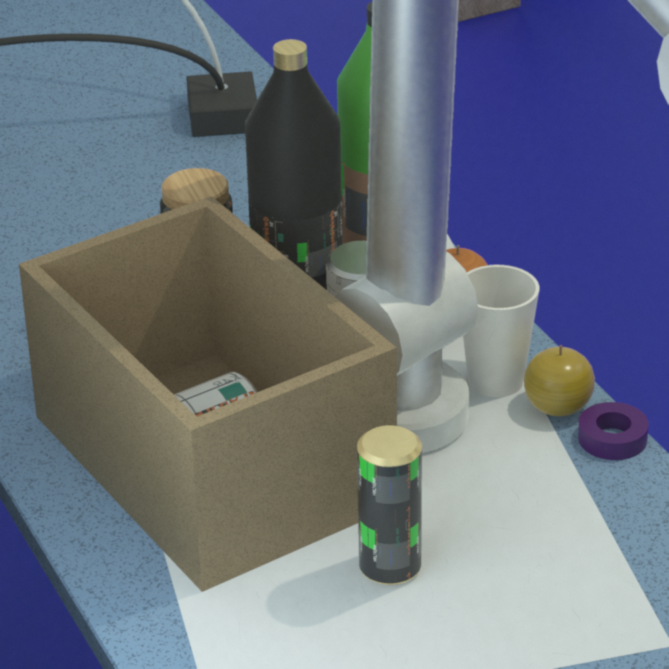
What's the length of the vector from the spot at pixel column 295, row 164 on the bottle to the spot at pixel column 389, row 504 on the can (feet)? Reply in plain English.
1.2ft
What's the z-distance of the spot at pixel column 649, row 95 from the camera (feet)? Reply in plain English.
About 13ft from the camera.
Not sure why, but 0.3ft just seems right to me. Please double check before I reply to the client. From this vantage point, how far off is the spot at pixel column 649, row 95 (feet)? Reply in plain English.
Approximately 13ft.
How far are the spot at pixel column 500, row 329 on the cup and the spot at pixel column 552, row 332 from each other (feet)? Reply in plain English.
It comes to 4.3ft.
